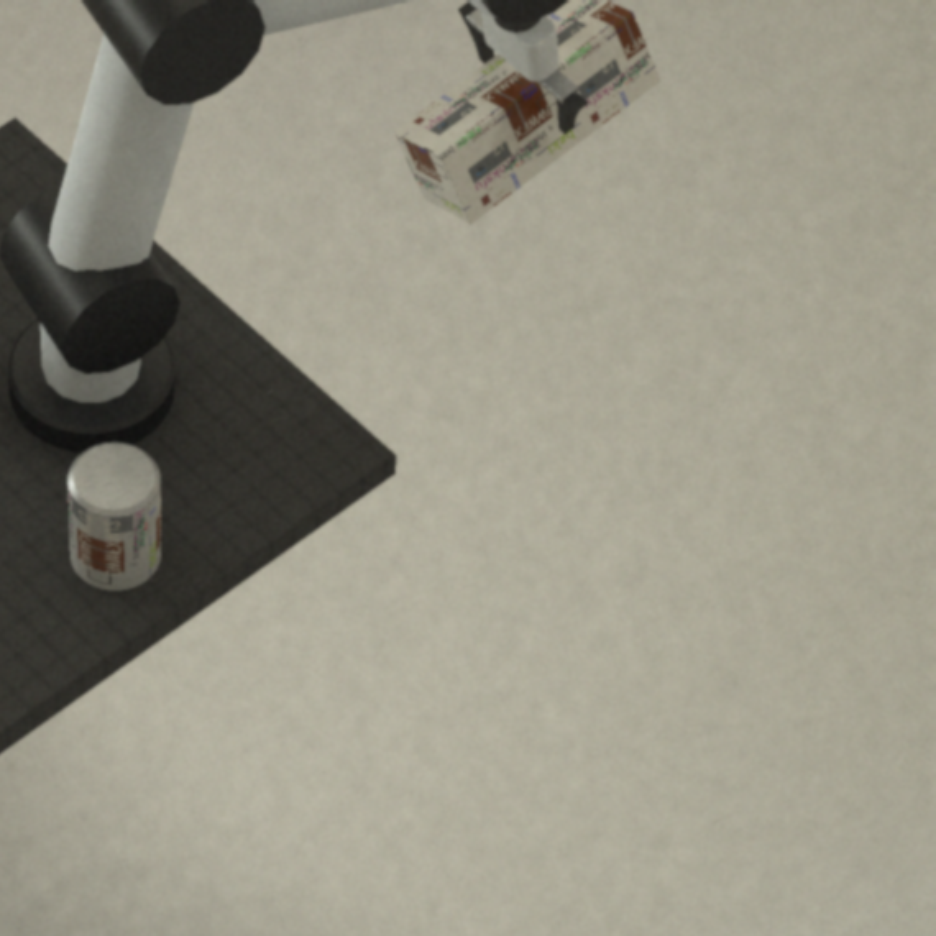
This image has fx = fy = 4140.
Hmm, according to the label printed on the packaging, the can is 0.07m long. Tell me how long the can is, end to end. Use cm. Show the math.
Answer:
Physical span ~ 7.0 cm (from the question)
There's nothing to calculate: the length is 7.0 cm.
